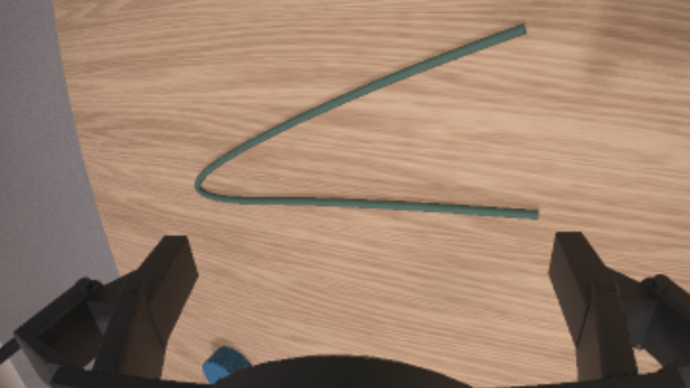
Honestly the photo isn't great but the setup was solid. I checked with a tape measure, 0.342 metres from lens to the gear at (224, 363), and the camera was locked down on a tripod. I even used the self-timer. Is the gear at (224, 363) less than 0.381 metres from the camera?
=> Yes
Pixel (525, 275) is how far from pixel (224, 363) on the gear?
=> 0.226 metres
